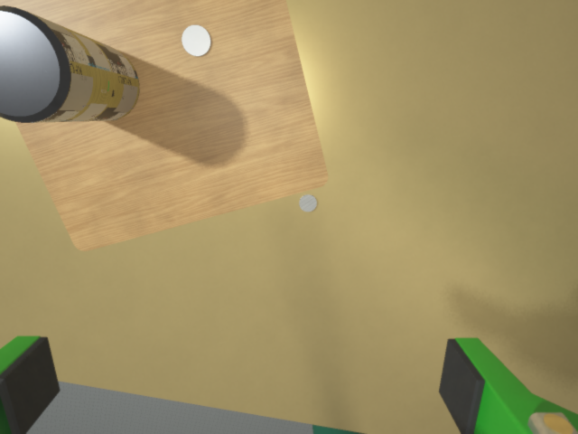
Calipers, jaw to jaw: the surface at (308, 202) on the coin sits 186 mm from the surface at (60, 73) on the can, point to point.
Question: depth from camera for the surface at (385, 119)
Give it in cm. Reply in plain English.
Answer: 27.7 cm from the camera.

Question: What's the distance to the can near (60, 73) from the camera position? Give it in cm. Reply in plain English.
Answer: It's 17 cm away.

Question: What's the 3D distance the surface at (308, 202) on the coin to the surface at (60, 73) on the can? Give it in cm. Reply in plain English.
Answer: The stated value is 18.6 cm.

